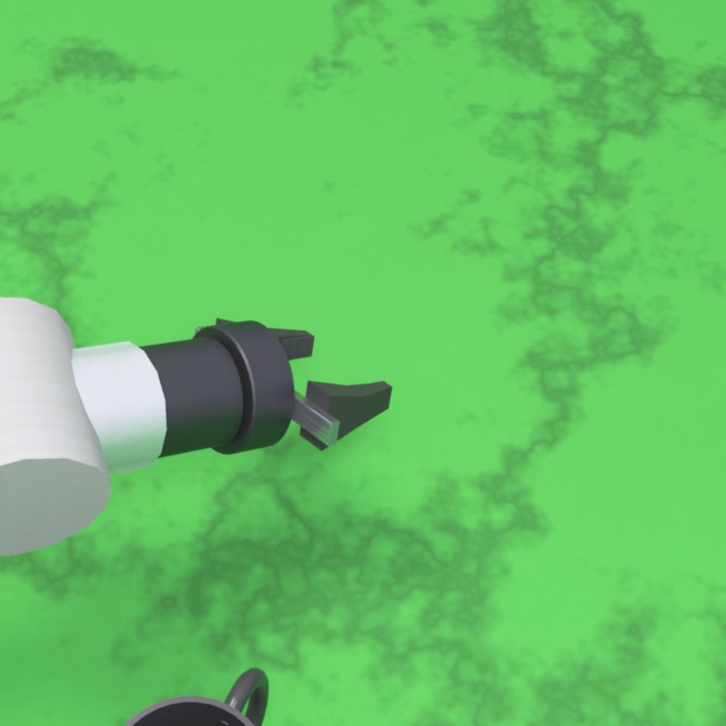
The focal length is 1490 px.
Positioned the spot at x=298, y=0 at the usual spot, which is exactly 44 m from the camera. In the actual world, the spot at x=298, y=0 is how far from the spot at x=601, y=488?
It comes to 18.1 in.

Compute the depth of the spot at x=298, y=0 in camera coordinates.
I think there's been a mix-up: it looks like 44.5 in, not 44 m.

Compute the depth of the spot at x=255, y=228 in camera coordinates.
I'd say 39.7 in.

